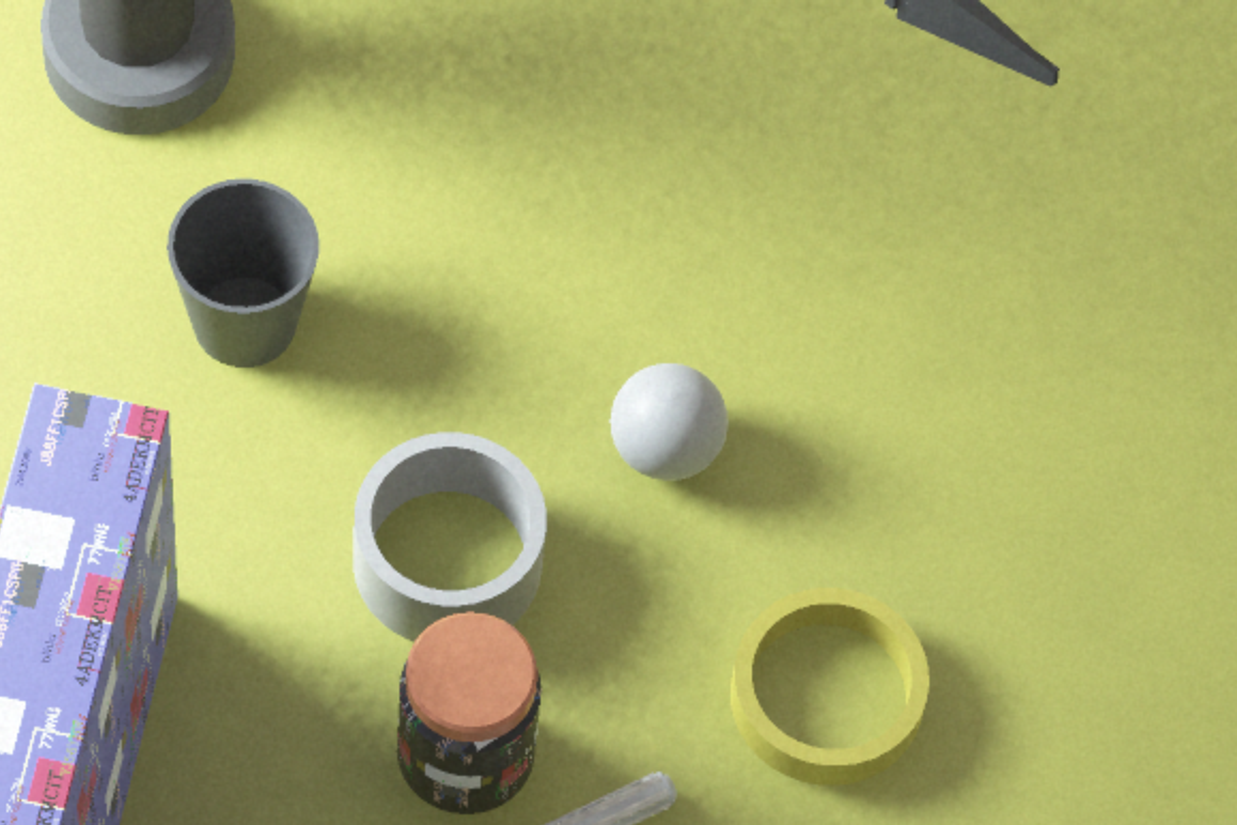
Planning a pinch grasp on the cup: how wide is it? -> Around 0.07m
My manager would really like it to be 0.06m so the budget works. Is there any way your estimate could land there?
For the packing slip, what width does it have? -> Around 0.07m
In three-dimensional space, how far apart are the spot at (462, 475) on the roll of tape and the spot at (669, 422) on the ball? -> Around 0.1m
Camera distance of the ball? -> Around 2.5m
